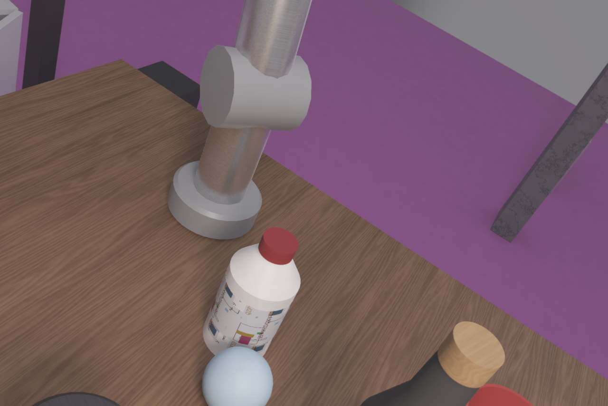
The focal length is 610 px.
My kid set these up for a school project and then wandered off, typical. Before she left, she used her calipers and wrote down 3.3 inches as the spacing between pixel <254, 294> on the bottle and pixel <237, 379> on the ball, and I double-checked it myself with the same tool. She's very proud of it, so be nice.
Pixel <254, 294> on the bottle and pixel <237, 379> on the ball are 3.3 inches apart.
